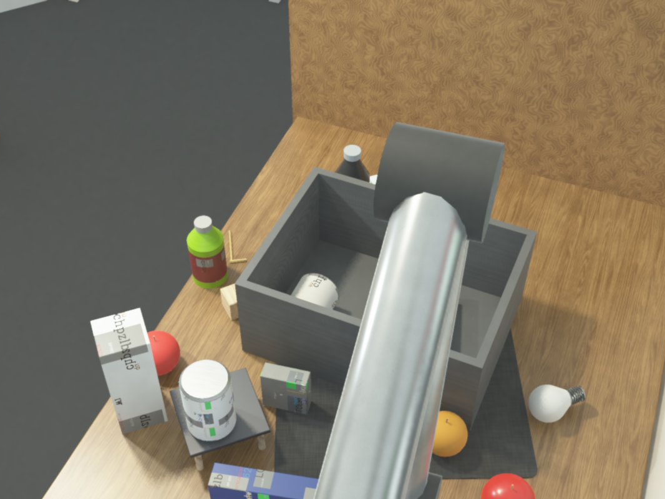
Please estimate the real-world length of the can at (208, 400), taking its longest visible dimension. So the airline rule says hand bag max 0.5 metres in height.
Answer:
around 0.12 metres
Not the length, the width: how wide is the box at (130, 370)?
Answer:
around 0.07 metres
